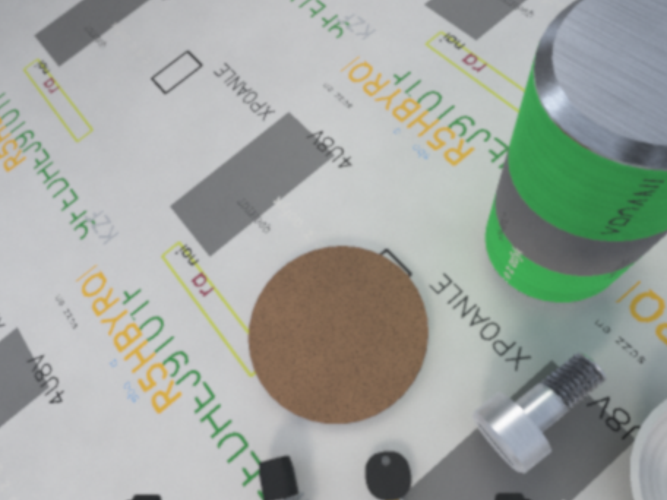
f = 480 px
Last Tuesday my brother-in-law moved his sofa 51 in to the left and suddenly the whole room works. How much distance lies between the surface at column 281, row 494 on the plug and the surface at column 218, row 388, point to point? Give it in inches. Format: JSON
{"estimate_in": 2.5}
